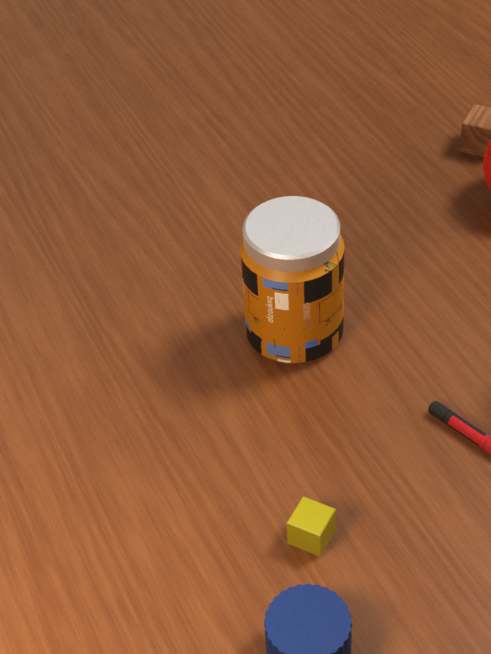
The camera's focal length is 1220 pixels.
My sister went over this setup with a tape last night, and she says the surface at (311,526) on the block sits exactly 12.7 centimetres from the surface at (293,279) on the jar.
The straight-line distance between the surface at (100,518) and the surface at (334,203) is 26.7 centimetres.
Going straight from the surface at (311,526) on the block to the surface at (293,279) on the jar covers 12.7 centimetres.
